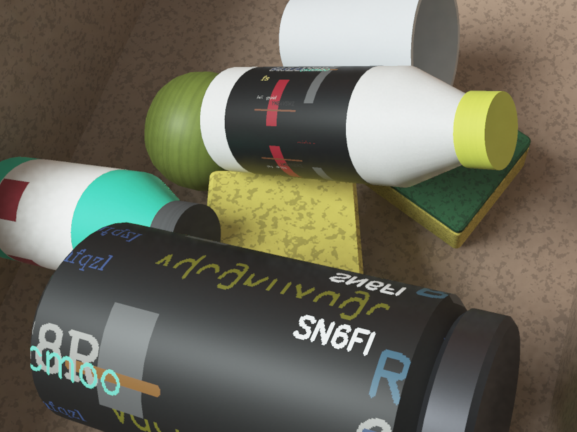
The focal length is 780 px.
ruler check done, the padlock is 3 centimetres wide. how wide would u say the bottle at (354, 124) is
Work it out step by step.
Depth ~ 31.8 cm
Endpoints: (359, 66), (359, 183)
Size in the image = 183 - 66 = 117 px
True size = depth * size in the image / focal length = 31.8 * 117 / 780 = 4.8 cm
